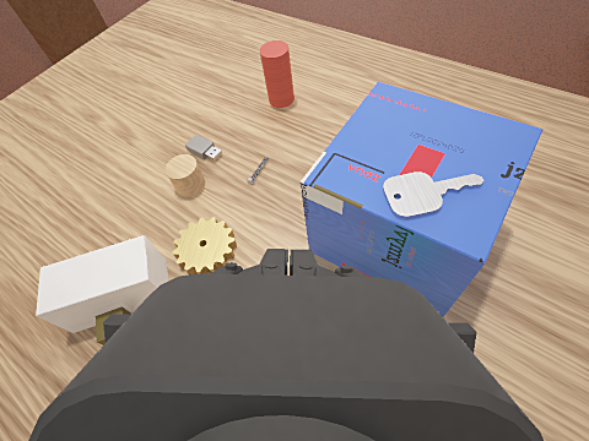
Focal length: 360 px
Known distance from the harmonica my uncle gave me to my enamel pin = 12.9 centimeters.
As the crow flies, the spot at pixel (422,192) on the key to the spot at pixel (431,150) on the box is 3.5 centimeters.
